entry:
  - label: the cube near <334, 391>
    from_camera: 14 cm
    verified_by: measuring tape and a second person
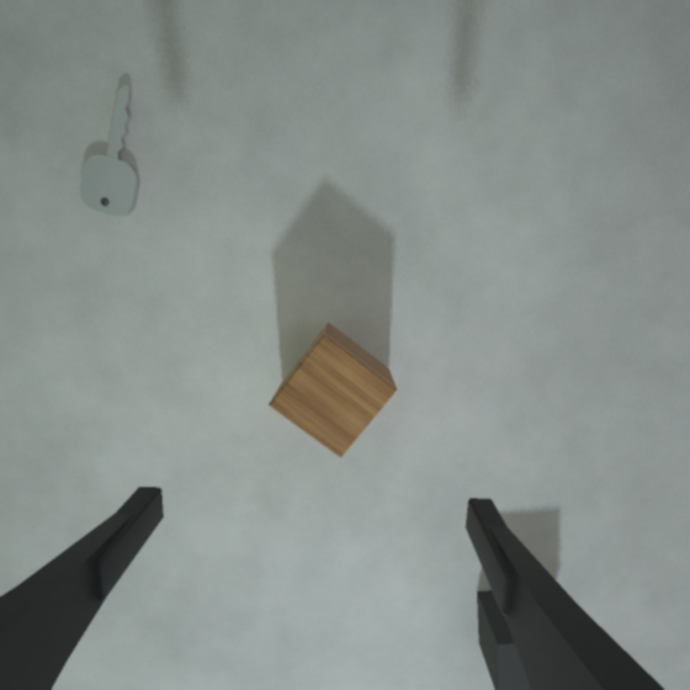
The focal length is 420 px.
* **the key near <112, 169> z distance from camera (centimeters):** 15.4
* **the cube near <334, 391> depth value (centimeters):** 14
